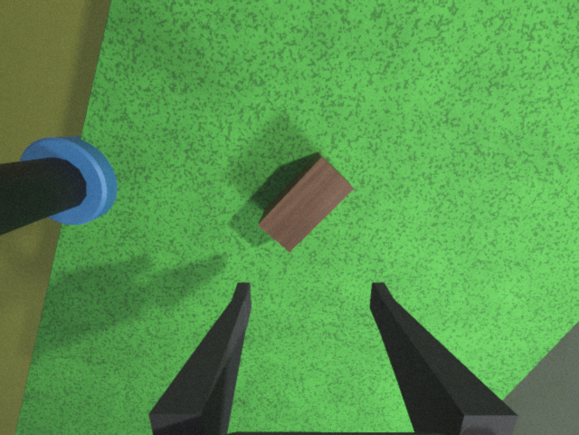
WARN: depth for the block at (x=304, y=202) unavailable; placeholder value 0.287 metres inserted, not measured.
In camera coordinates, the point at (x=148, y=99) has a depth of 0.277 metres.
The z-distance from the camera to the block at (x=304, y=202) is 0.248 metres.
